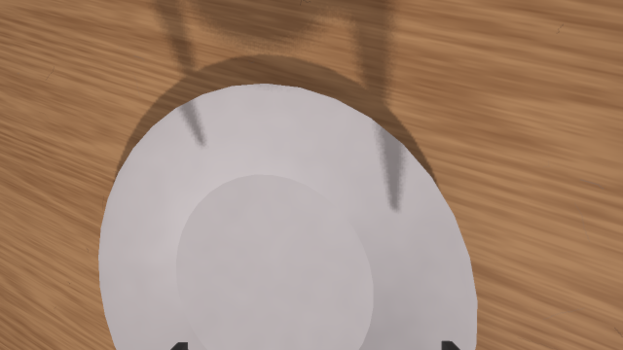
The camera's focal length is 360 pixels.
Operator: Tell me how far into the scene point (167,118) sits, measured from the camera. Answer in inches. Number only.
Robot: 6.6
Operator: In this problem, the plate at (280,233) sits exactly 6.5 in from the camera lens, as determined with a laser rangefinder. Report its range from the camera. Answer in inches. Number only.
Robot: 6.5
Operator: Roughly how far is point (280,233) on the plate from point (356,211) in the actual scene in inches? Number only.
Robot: 1.5
